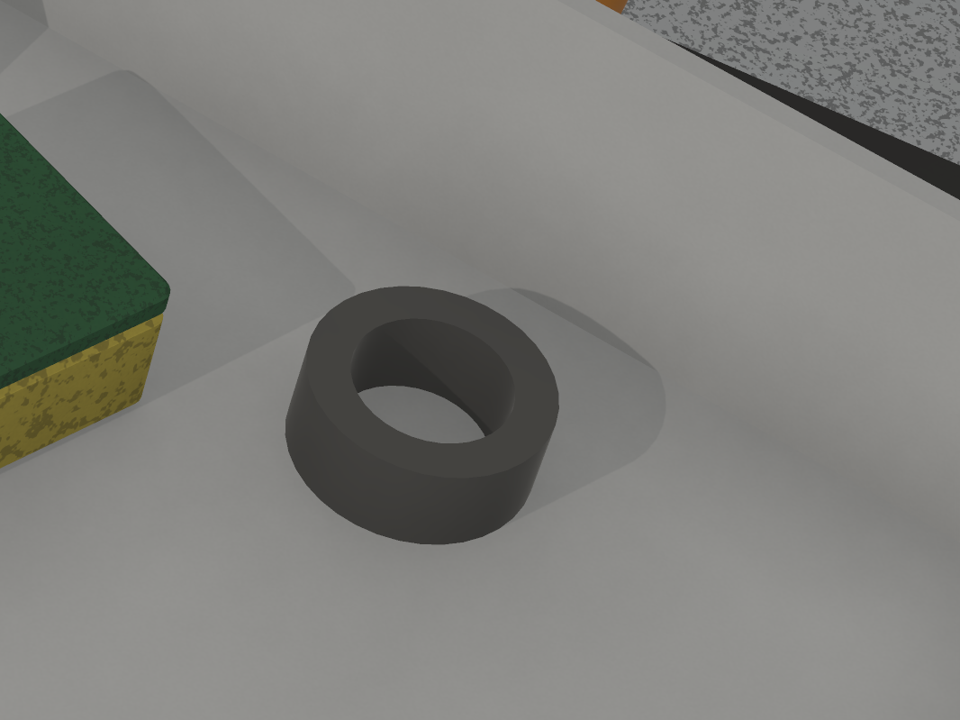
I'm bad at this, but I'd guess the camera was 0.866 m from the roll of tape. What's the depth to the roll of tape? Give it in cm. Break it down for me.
Real size ≈ 4.8 cm
Edges: (298, 377), (543, 453)
Size in pixels = √((543 − 298)² + (453 − 377)²) = 257 px
Focal length ≈ 4620 px
Distance = focal length × real size / size in pixels = 4620 × 4.8 / 257 = 86.3 cm
